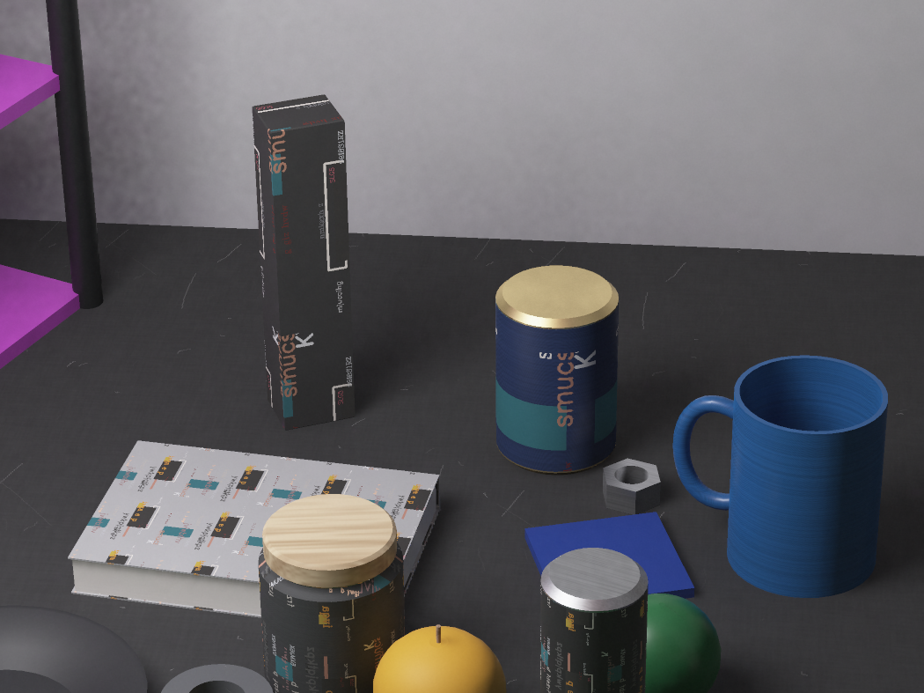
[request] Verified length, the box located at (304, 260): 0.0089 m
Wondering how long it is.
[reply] I think there's been a mix-up: it looks like 0.2 m, not 0.0089 m.
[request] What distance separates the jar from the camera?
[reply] Around 1.5 m.
